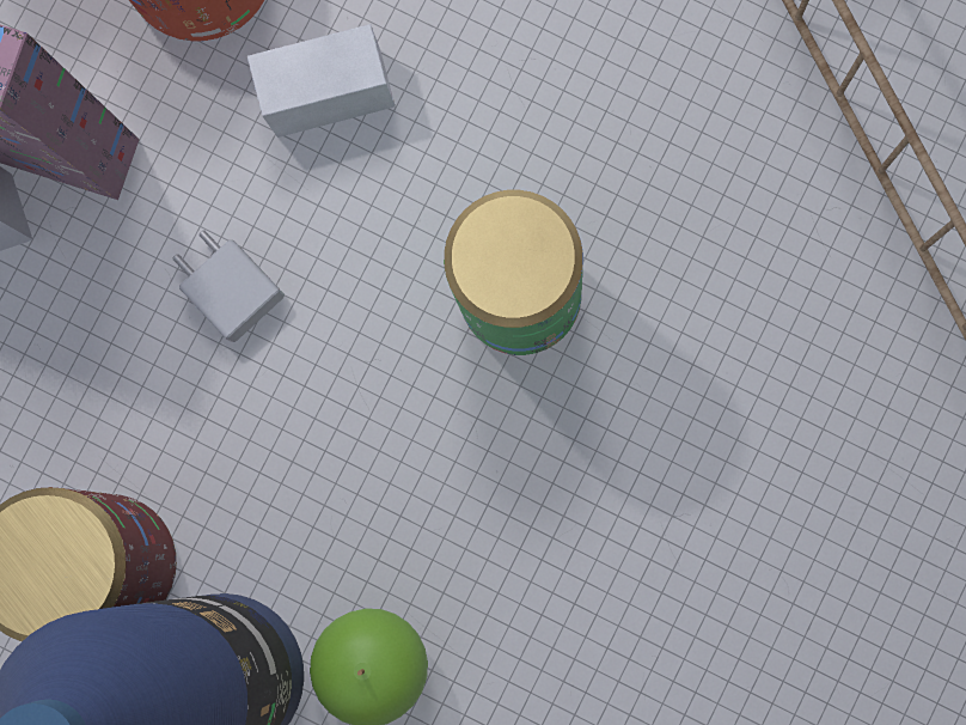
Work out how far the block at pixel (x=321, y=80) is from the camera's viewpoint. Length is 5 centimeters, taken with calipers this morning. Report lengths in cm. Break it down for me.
Real size ≈ 5.0 cm (as stated)
Edge pixels: (257, 98), (384, 64)
Size in the image = √((384 − 257)² + (98 − 64)²) = 131 px
Focal length ≈ 1650 px
Depth = focal length × real size ÷ size in the image = 1650 × 5.0 ÷ 131 = 63.0 cm
